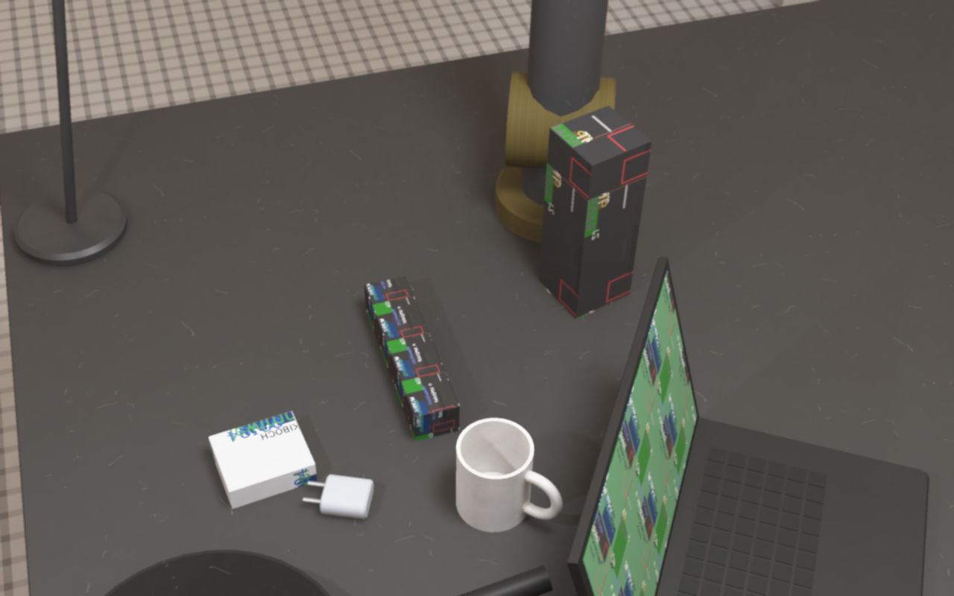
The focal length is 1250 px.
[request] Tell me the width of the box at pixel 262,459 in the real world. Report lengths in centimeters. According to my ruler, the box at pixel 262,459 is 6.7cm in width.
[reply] 6.7cm
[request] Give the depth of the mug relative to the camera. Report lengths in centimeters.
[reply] 88.4cm
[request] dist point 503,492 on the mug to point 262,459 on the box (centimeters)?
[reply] 18.5cm
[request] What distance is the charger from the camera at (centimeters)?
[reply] 91.6cm
